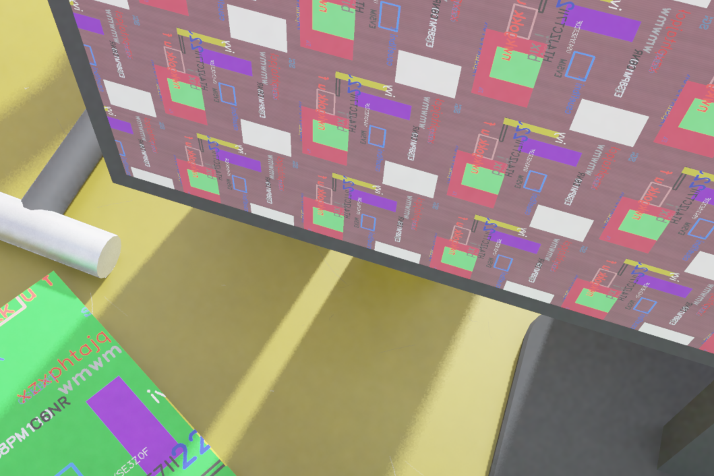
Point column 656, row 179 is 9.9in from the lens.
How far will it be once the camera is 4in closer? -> 5.9in
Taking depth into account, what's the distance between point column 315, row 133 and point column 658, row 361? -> ~11.4in
